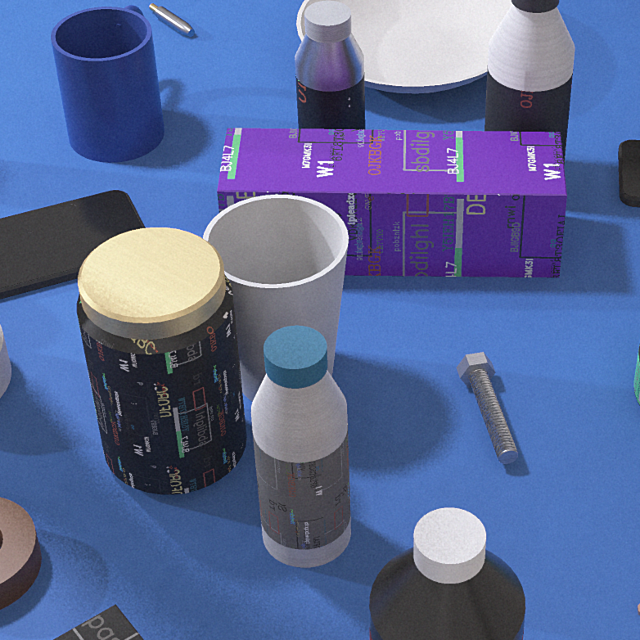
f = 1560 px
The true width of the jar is 7.7 cm.
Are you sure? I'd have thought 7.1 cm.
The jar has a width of 7.7 cm.
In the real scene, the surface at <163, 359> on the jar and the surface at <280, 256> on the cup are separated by 14.4 cm, point to point.
